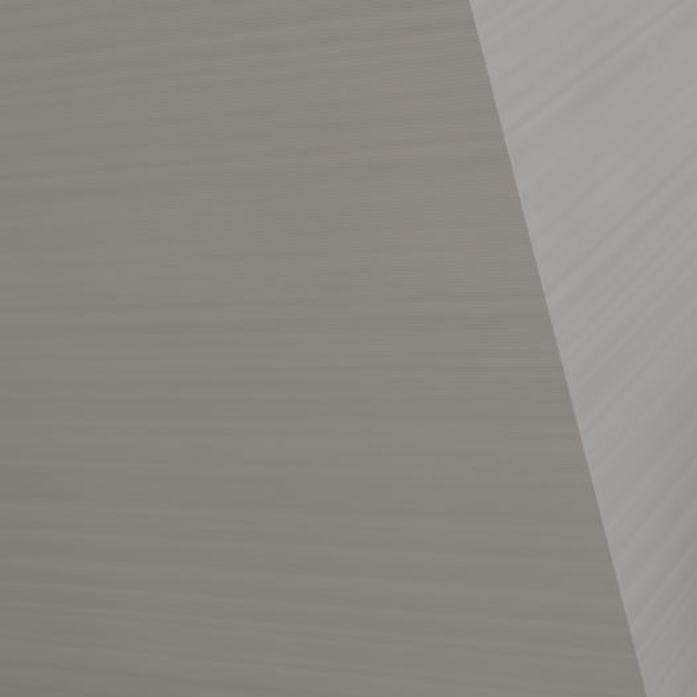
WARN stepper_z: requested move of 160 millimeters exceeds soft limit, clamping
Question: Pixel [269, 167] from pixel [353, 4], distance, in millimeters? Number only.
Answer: 33

